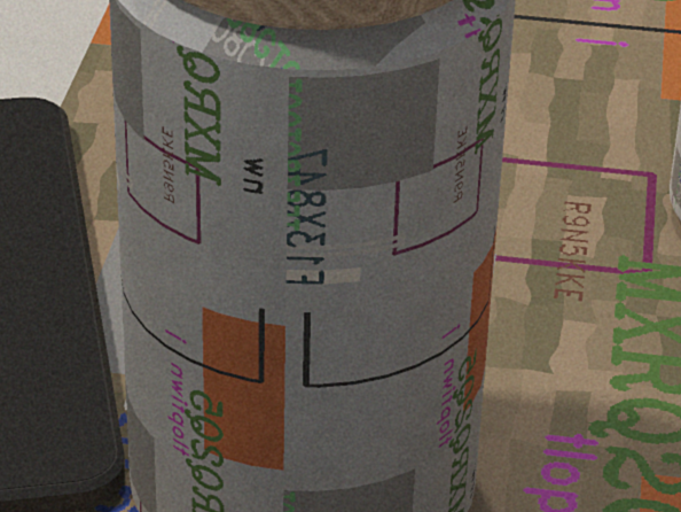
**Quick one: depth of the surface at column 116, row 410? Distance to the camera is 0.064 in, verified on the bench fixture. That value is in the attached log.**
0.064 in can't be right. It looks like about 19.2 in.

